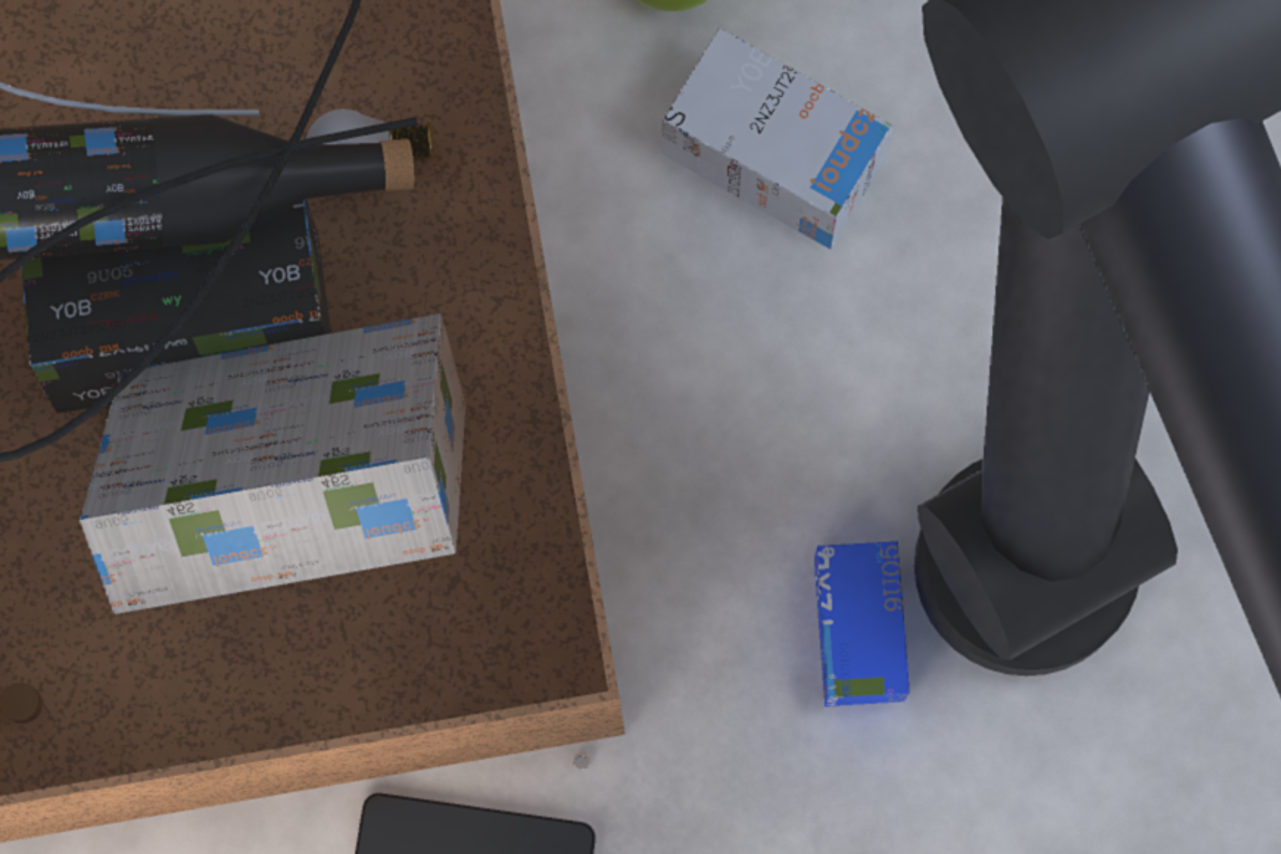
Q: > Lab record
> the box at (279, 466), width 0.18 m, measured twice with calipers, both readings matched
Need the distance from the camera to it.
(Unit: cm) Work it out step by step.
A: Actual size = 18.0 cm (your figure)
Endpoints: (86, 499), (463, 430)
Apparent size = sqrt((463 - 86)^2 + (499 - 430)^2) = 383 px
Focal length ≈ 2850 px
Distance = focal length * actual size / apparent size = 2850 * 18.0 / 383 = 133.9 cm
